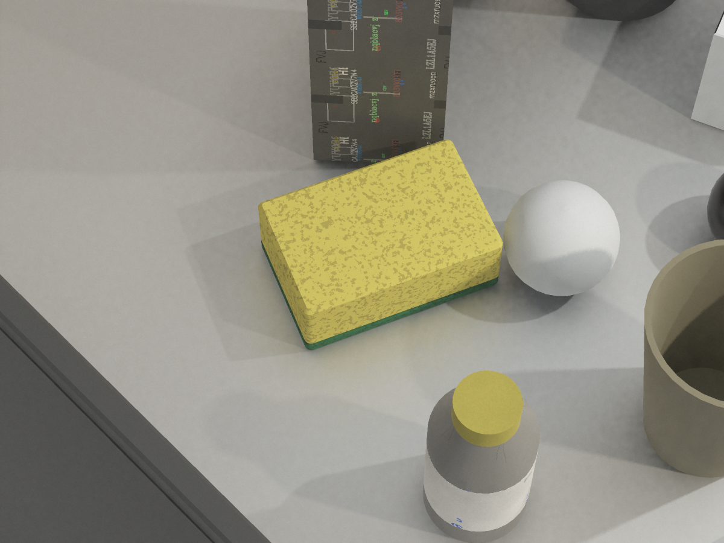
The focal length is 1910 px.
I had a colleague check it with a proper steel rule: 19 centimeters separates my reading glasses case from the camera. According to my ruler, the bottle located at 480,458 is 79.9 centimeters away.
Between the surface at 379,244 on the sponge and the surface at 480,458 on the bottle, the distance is 14 centimeters.
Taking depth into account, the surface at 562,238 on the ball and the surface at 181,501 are 45.8 centimeters apart.
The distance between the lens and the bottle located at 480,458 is 79.9 centimeters.
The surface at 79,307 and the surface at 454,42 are 24.2 centimeters apart.
